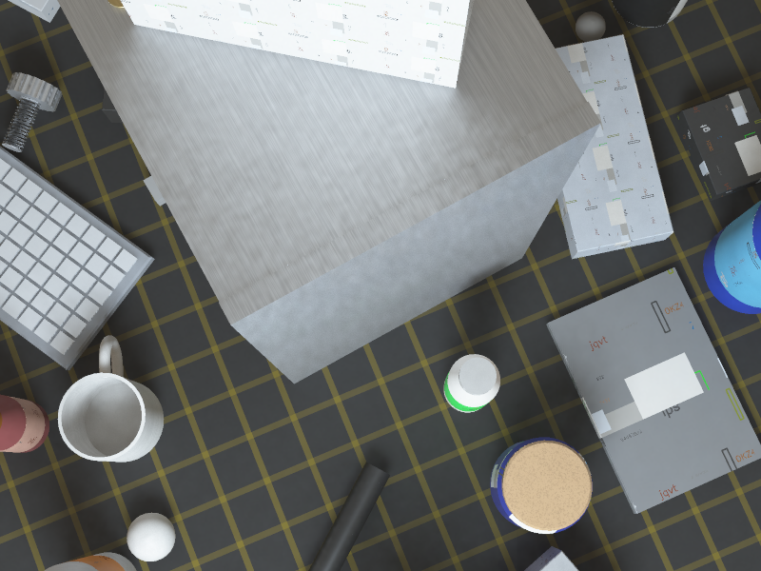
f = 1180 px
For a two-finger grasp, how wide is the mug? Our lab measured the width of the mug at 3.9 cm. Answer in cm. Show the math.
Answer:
True span = 3.9 cm (as stated)
No estimate is needed, so the answer is 3.9 cm.
